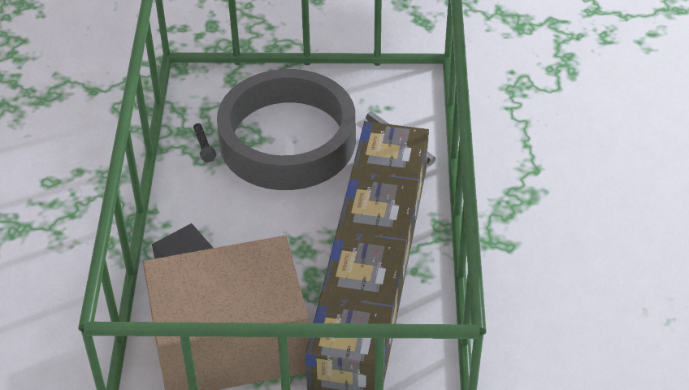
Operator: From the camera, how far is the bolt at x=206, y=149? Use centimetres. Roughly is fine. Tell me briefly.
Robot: Somewhere near 87 cm.
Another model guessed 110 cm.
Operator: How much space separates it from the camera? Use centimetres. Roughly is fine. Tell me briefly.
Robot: Approximately 87 cm.
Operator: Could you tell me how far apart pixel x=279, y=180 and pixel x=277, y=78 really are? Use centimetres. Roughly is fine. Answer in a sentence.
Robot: It comes to 9 cm.
